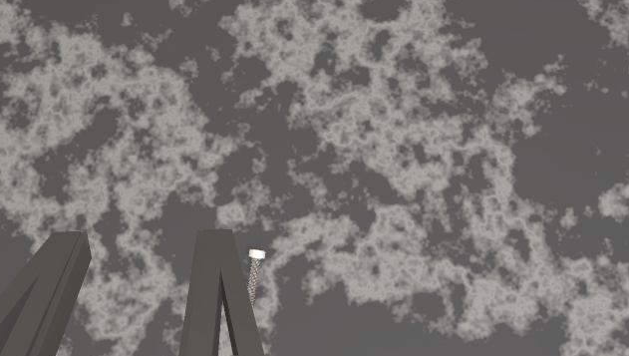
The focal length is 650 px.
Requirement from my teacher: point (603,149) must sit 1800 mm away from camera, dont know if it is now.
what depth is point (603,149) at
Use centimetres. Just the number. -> 39.8
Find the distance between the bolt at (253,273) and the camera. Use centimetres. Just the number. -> 37.2
